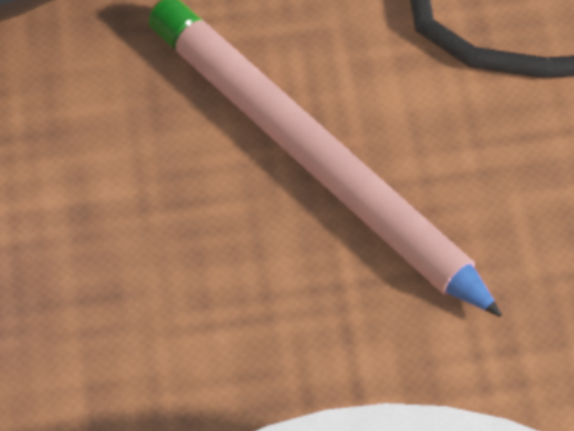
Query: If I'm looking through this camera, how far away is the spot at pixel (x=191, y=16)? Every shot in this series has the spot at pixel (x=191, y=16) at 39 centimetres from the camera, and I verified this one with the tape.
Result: 39 centimetres.
